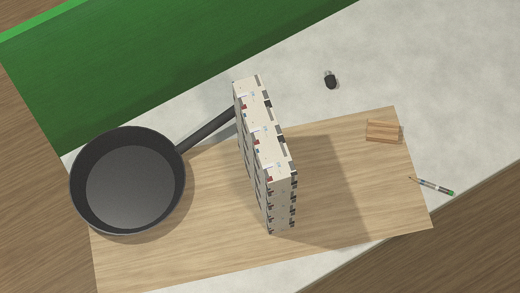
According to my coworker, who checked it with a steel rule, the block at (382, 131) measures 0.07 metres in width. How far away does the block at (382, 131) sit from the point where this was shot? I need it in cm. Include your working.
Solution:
Physical size = 7.0 cm, as given
Opposite edges: (367, 129), (398, 133)
Apparent size = √((398 − 367)² + (133 − 129)²) = 31 px
Focal length ≈ 810 px
Distance = focal length × physical size / apparent size = 810 × 7.0 / 31 = 182.9 cm
